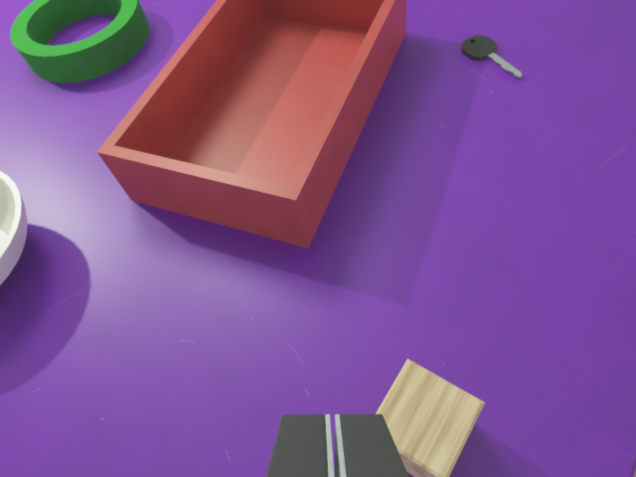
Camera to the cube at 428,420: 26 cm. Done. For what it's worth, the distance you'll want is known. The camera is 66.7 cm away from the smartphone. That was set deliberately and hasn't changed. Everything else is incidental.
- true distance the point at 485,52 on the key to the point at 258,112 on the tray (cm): 22.3
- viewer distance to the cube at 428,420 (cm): 26
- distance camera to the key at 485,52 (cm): 47.3
